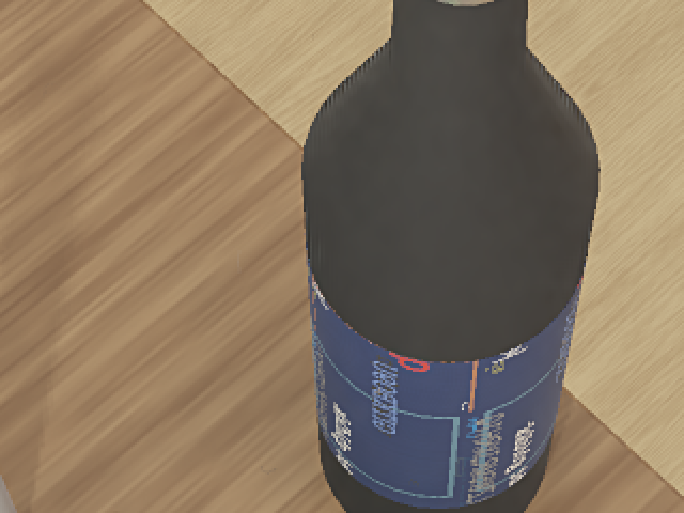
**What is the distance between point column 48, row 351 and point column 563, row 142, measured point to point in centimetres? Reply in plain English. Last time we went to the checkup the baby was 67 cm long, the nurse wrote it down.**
From point column 48, row 351 to point column 563, row 142 it is 27 cm.

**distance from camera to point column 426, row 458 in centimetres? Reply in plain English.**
The range from the camera to point column 426, row 458 is 63 cm.

